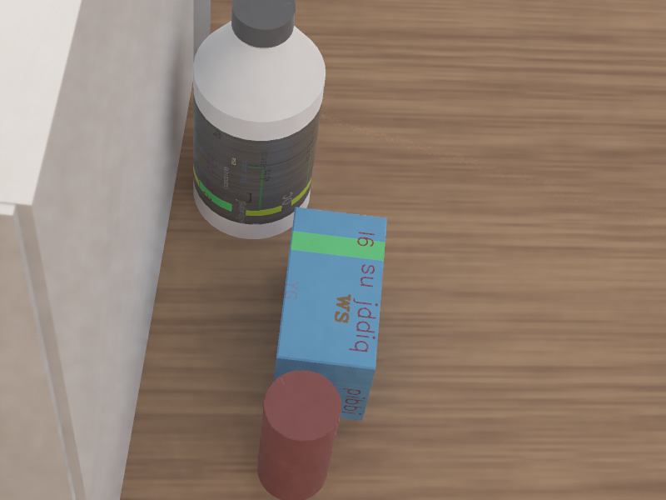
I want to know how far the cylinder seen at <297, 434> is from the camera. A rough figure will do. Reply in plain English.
The cylinder seen at <297, 434> has a depth from the camera of 0.59 m.
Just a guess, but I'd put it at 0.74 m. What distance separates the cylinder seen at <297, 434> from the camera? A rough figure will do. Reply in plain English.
Seen from the camera, the cylinder seen at <297, 434> lies at a depth of 0.59 m.
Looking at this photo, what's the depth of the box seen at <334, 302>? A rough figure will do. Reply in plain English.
The camera sees the box seen at <334, 302> at a depth of 0.65 m.
